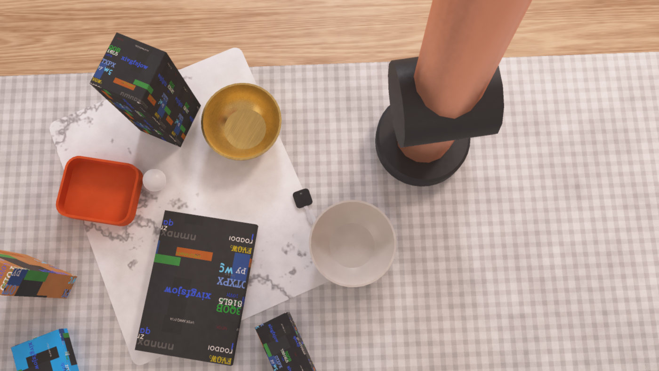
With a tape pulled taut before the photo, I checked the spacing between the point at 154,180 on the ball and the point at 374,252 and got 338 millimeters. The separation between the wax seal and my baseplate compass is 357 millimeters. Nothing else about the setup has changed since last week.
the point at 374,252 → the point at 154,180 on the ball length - 338 millimeters
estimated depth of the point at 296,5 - 1943 millimeters
